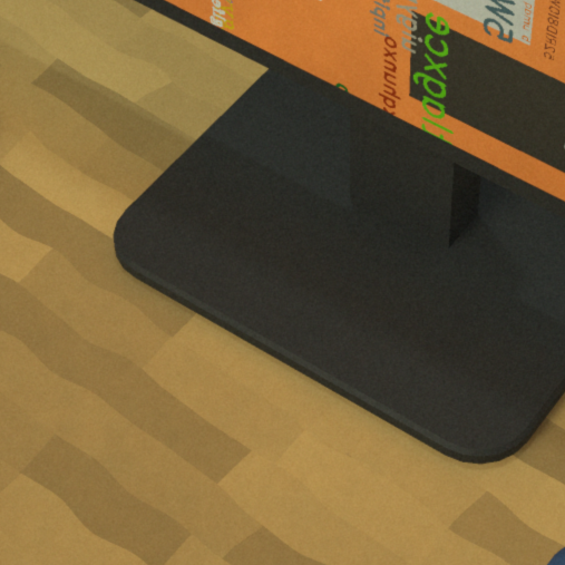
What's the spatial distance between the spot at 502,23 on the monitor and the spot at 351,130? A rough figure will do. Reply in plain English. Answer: roughly 14 centimeters
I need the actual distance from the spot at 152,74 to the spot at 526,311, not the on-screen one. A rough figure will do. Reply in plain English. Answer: Around 24 centimeters.
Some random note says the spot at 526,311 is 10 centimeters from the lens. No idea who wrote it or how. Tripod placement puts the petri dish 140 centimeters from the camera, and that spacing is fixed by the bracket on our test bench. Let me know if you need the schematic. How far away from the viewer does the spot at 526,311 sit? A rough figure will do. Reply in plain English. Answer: That's 80 centimeters.
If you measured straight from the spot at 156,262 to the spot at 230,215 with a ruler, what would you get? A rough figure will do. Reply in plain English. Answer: ~4 centimeters
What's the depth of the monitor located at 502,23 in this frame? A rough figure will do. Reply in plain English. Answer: 68 centimeters or so.
